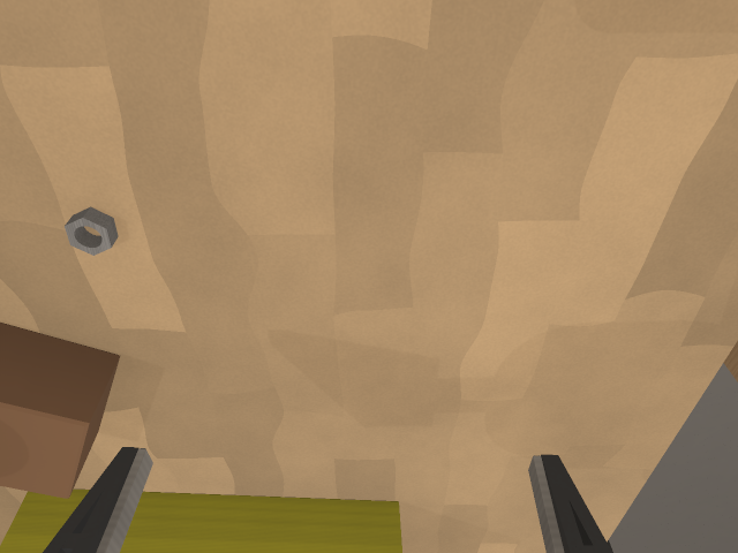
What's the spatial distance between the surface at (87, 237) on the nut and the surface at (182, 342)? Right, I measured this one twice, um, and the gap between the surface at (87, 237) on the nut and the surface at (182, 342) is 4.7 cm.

4.7 cm

